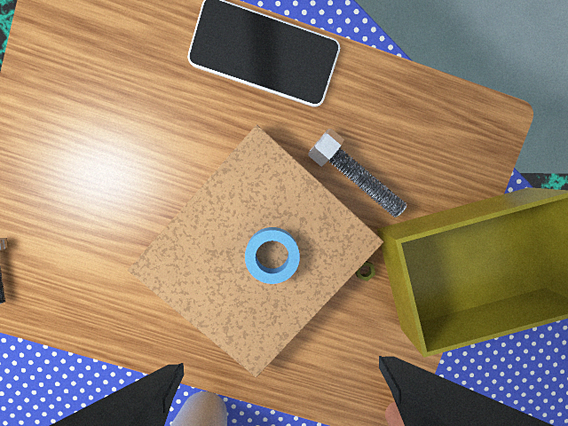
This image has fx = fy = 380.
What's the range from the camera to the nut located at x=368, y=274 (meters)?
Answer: 0.413 m
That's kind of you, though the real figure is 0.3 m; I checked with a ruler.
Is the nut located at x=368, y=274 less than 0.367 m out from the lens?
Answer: Yes
